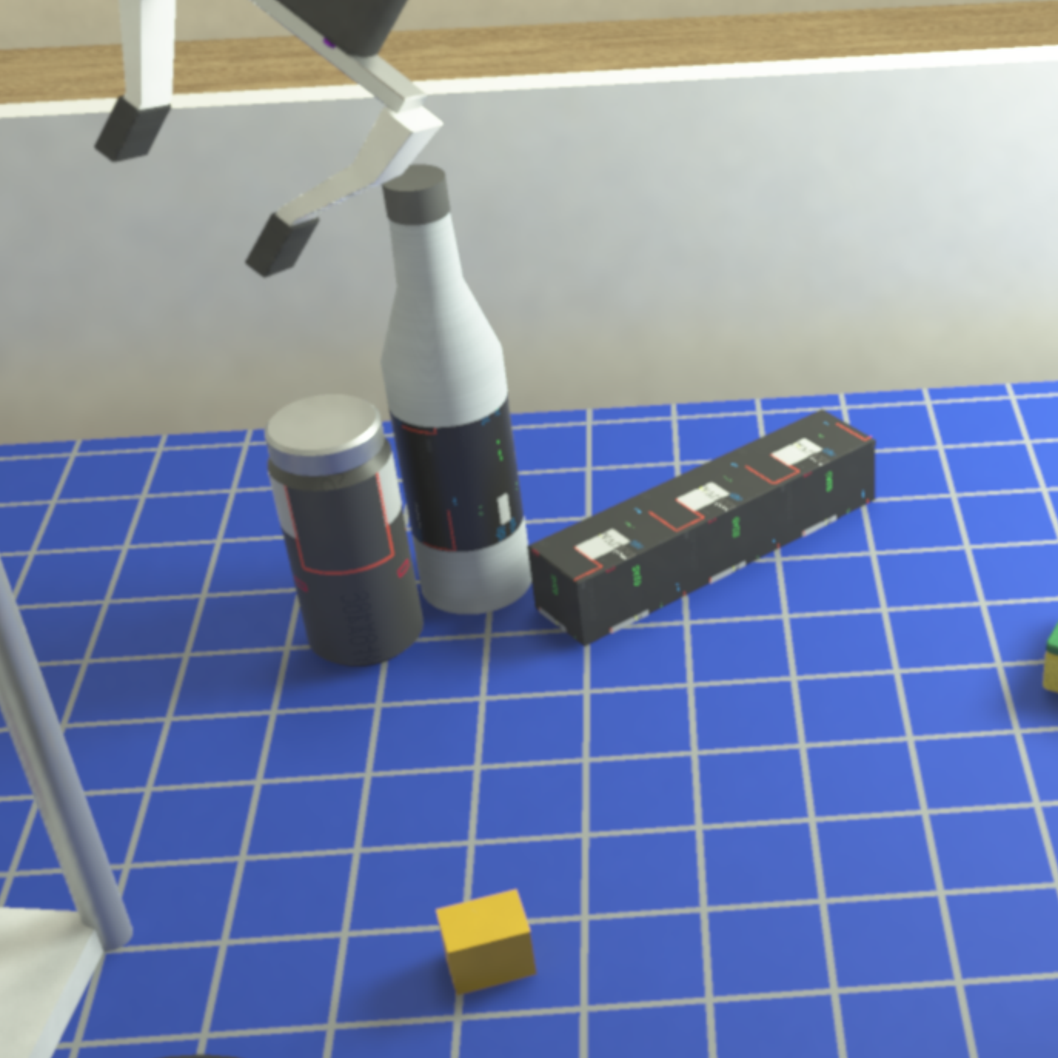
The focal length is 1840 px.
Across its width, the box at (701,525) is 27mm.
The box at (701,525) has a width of 27mm.
